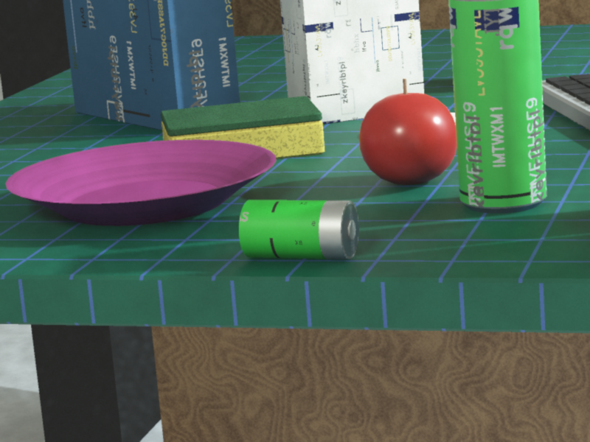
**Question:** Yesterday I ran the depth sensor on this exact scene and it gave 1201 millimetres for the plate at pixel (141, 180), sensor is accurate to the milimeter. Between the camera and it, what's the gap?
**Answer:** 1201 millimetres

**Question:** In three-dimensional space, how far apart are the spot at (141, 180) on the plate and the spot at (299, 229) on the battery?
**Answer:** 248 millimetres

